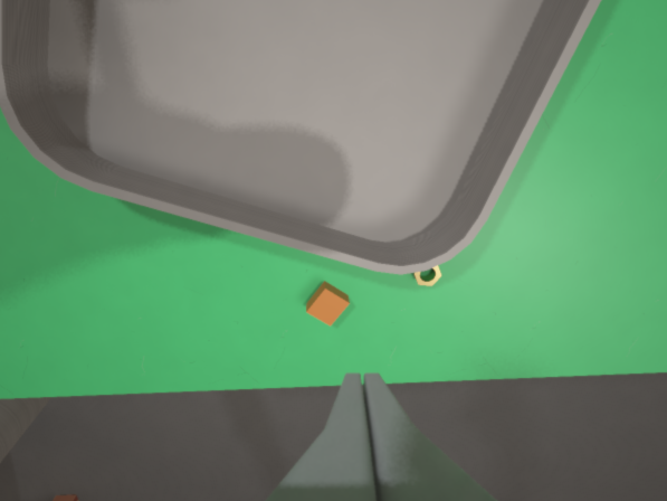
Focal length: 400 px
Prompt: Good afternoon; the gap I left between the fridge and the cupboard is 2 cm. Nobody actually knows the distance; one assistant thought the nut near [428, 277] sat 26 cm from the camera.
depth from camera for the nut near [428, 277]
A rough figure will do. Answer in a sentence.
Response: I'd estimate 33 cm.

